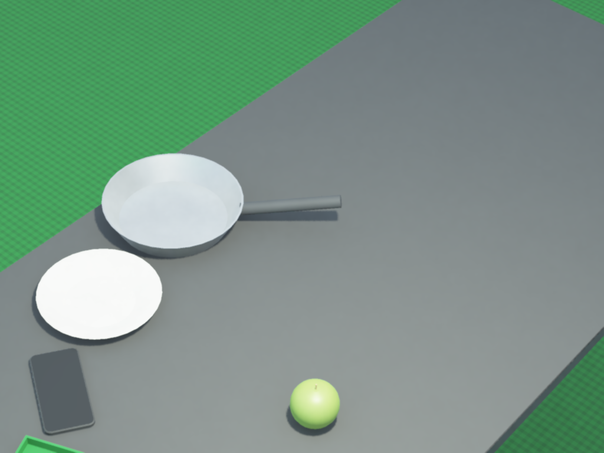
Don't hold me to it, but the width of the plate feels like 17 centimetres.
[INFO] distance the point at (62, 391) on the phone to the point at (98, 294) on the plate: 21 centimetres
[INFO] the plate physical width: 20 centimetres
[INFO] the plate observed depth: 217 centimetres
